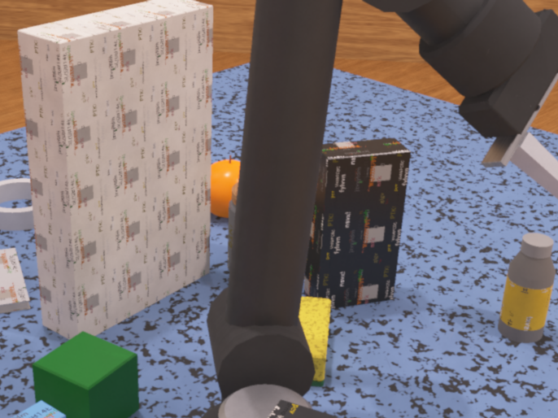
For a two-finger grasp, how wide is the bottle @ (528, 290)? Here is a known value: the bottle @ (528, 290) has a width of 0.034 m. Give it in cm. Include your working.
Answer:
Physical span = 3.4 cm (from the question)
Answer: 3.4 cm
